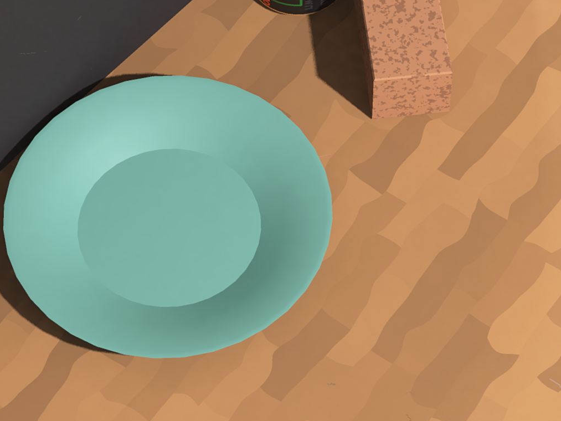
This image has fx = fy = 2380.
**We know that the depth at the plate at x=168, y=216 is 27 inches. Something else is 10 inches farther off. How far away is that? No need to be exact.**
37 inches

